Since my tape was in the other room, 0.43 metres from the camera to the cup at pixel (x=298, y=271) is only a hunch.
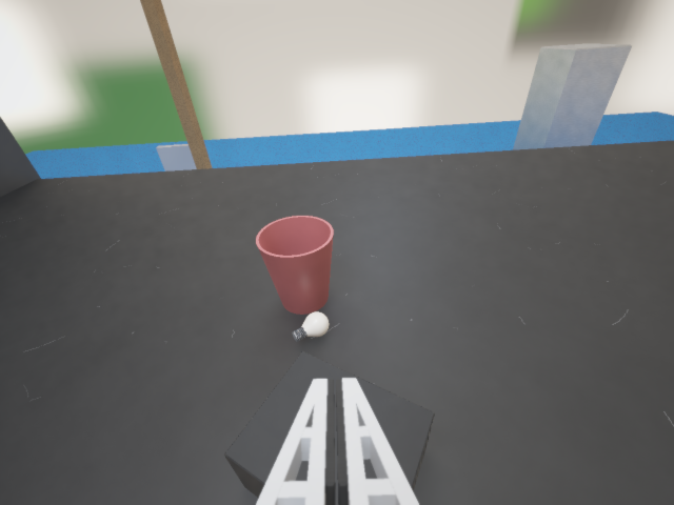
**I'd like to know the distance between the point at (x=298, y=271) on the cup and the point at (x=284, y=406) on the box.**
0.133 metres.

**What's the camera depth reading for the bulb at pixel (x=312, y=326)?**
0.32 metres.

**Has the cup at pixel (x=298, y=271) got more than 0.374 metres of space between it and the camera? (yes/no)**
No.

